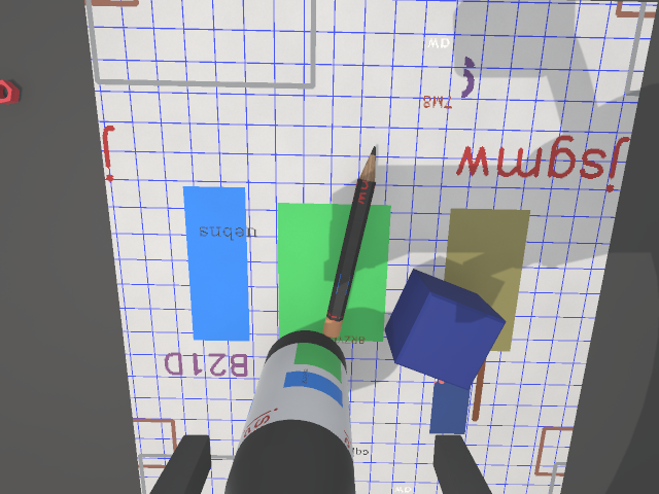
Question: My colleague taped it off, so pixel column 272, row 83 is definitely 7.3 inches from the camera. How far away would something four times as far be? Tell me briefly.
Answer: That would be 29.2 inches.

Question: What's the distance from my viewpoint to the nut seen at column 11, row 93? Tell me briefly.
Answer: The camera is 7.2 inches from the nut seen at column 11, row 93.

